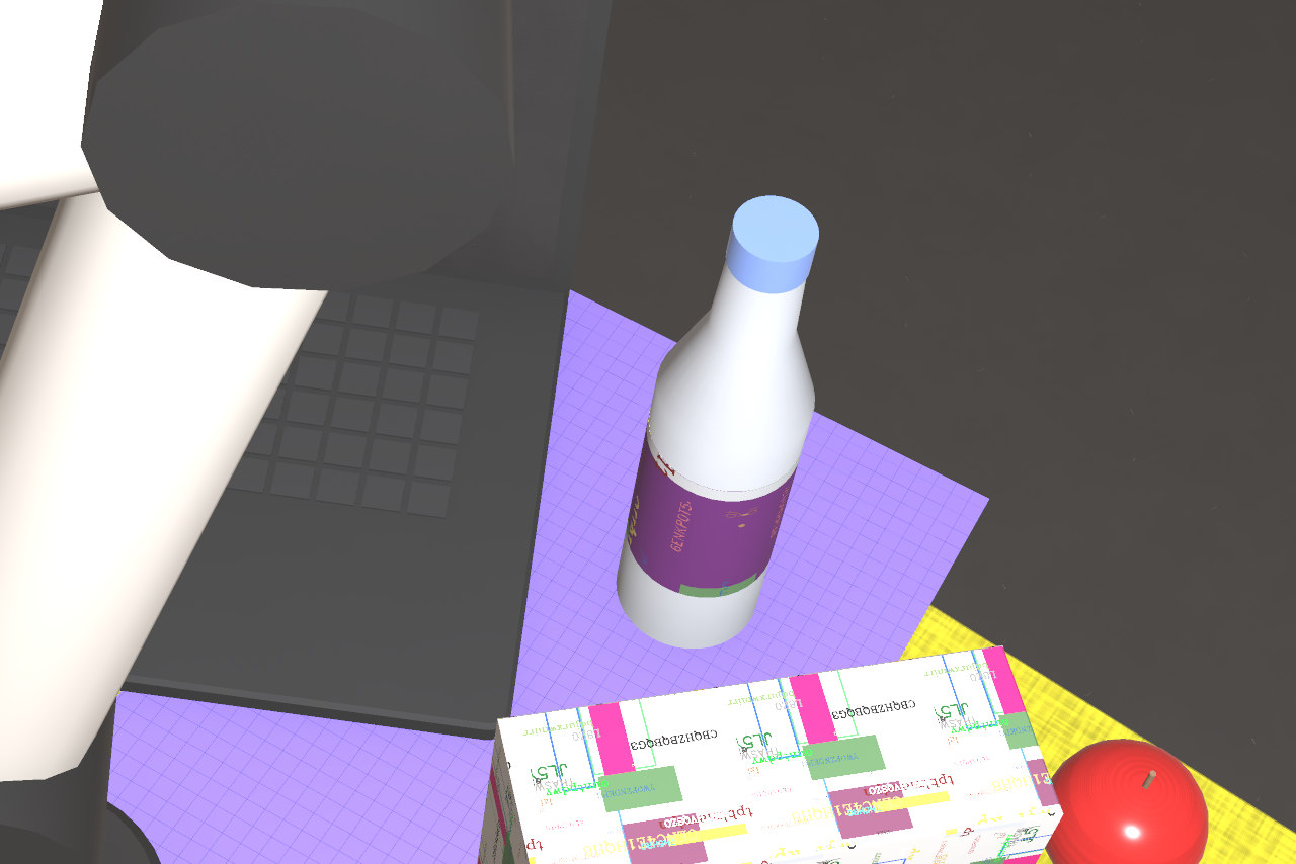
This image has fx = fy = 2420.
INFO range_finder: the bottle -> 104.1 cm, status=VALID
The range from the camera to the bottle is 104.1 cm.
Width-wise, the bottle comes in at 6.8 cm.
